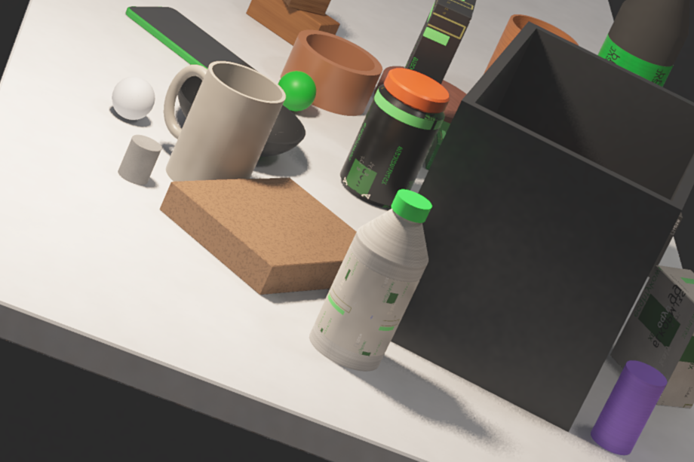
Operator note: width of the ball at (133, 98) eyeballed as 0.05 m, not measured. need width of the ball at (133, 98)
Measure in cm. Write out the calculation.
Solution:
Depth ≈ 240.7 cm
Edges: (118, 83), (148, 112)
Span in pixels = √((148 - 118)² + (112 - 83)²) = 42 px
Focal length ≈ 2630 px
Real span = depth · span in pixels / focal length = 240.7 · 42 / 2630 = 3.8 cm
